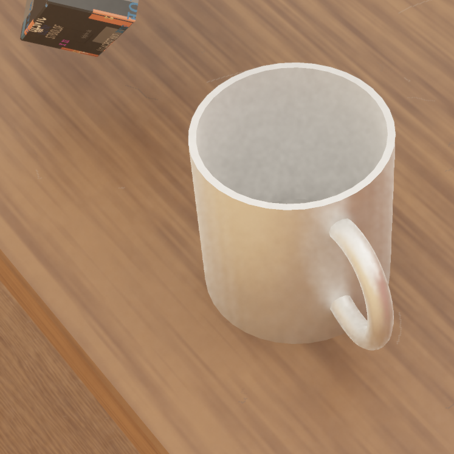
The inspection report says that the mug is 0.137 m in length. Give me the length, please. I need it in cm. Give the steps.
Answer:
Physical span = 13.7 cm (as stated)
There's nothing to calculate: the length is 13.7 cm.
